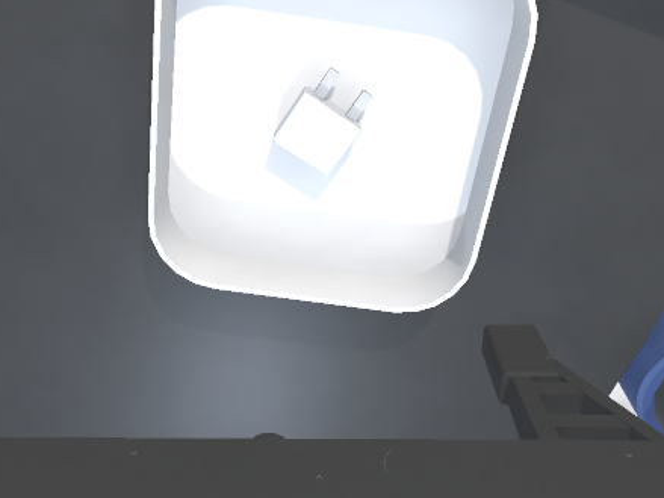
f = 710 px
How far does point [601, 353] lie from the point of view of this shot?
About 0.491 m.

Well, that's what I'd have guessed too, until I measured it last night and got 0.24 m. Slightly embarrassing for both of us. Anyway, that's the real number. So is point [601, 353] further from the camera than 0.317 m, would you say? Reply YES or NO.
NO

